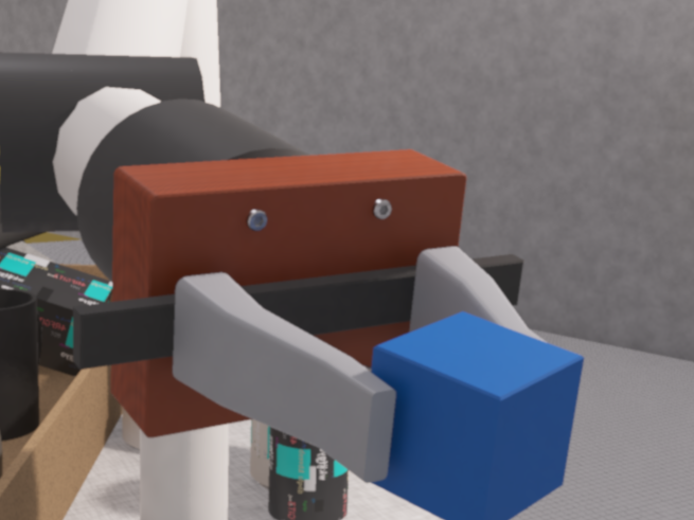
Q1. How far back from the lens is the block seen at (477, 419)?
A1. 0.208 m

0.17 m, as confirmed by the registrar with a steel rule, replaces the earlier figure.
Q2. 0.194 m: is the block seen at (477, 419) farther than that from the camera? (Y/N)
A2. N

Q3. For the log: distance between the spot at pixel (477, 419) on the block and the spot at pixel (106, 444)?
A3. 0.589 m

